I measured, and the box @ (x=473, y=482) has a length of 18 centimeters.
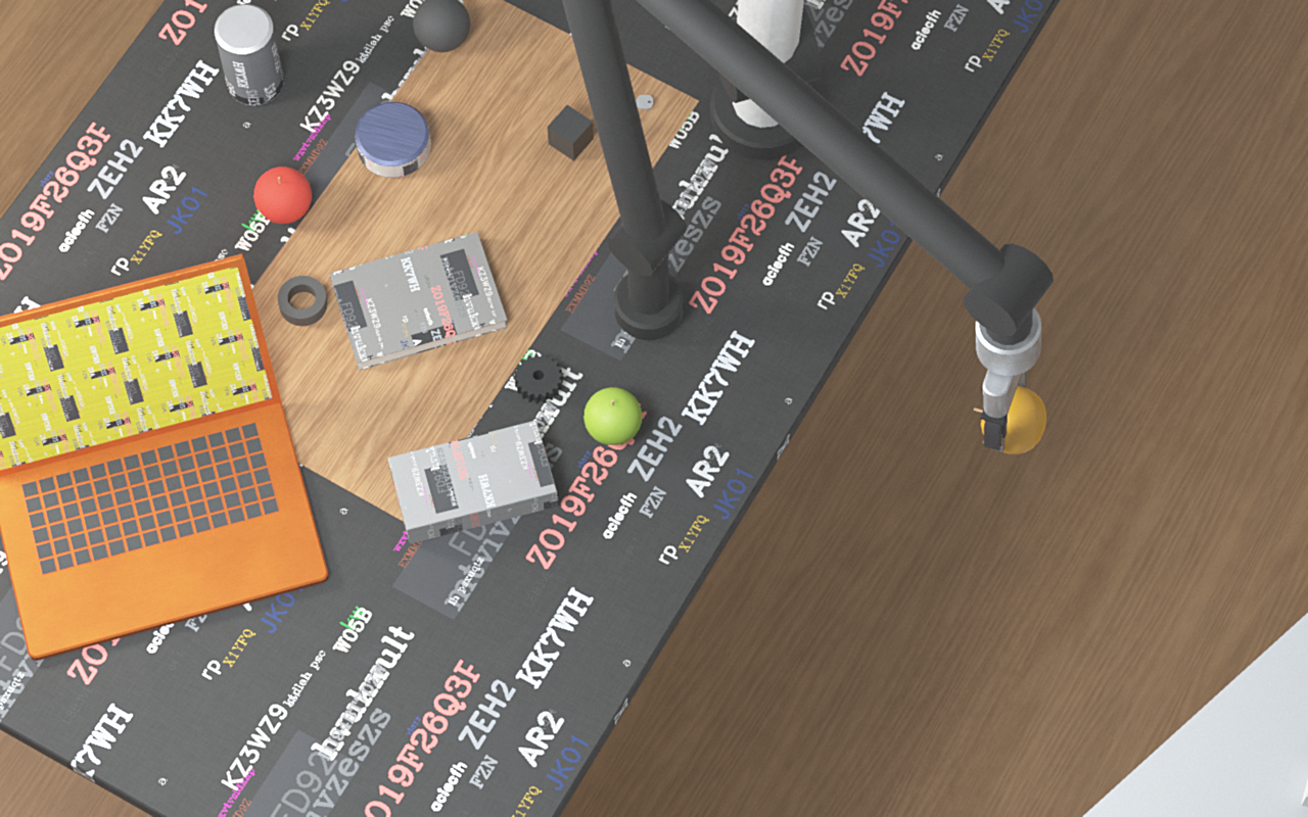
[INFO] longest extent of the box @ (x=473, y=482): 18 centimeters
